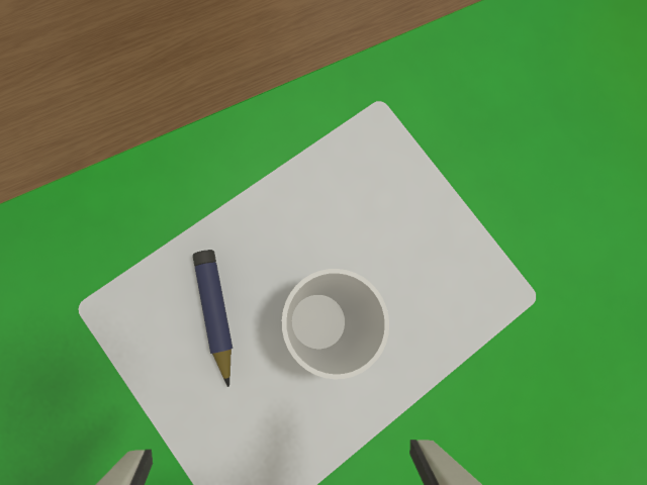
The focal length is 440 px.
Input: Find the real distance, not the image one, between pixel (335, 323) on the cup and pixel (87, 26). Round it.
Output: 128 cm
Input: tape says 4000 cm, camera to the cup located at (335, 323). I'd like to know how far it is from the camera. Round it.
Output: 4000 cm can't be right. It looks like about 36 cm.
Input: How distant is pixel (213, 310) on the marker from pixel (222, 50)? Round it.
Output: 113 cm
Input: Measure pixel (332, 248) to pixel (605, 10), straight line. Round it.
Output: 37 cm
